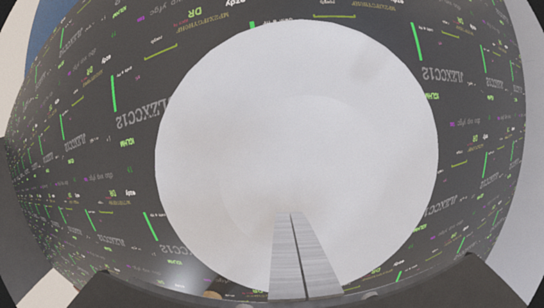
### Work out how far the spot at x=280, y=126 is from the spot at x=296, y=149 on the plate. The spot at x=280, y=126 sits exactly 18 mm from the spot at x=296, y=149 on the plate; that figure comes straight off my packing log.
18 mm.

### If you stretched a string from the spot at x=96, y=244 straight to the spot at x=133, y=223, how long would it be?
136 mm.

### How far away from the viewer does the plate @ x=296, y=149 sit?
116 mm.

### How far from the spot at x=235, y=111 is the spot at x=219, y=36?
54 mm.

